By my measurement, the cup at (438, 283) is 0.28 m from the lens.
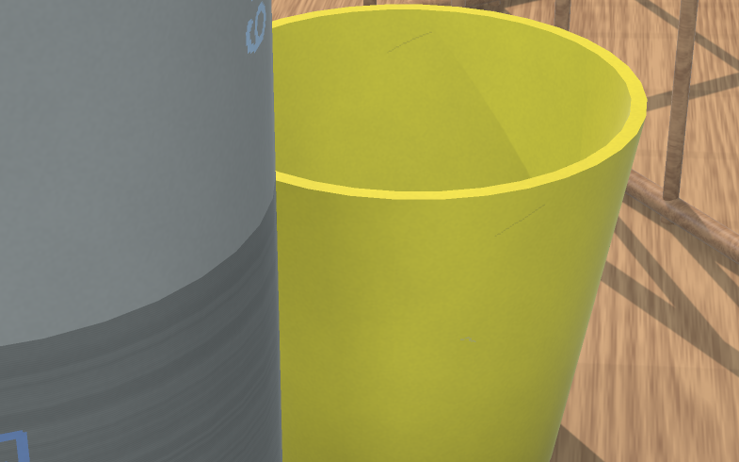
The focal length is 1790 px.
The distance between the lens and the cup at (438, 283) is 0.28 m.
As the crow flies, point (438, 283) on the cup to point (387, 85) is 0.072 m.
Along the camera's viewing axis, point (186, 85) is 0.189 m out.
